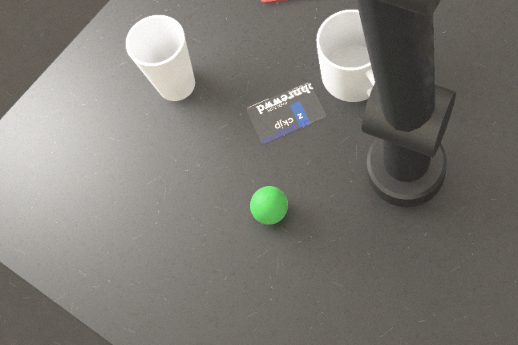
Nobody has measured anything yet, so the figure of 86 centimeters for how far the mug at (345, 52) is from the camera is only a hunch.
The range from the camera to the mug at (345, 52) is 108.3 centimeters.
